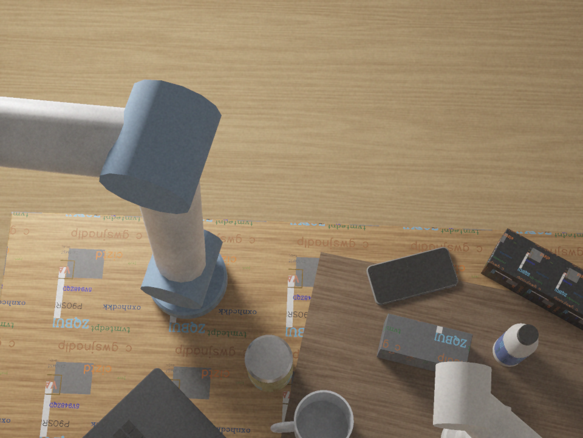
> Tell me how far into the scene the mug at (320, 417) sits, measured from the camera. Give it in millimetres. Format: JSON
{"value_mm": 1561}
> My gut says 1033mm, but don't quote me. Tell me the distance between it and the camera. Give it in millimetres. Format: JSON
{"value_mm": 1561}
